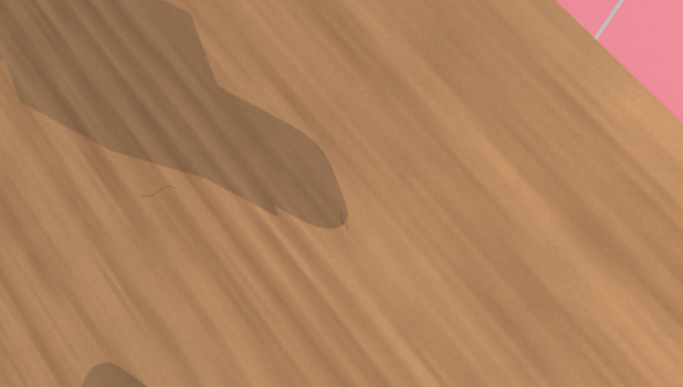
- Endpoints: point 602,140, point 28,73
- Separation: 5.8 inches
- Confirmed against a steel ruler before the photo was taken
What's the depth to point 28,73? The camera is 9 inches from point 28,73.
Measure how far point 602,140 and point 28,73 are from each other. I get 5.8 inches.
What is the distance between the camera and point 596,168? 6.5 inches.
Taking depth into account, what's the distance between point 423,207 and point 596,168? 1.4 inches
